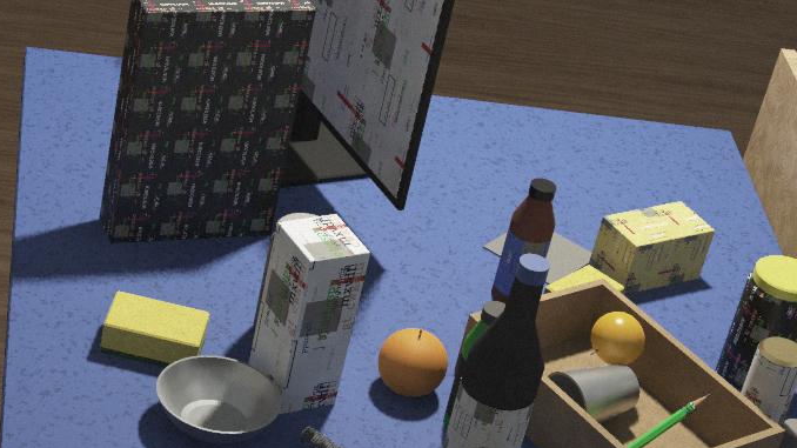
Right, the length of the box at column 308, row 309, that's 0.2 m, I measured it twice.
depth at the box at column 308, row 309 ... 2.1 m.
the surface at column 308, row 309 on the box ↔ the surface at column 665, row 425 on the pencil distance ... 0.4 m.
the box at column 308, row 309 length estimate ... 0.2 m.
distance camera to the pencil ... 2.2 m.
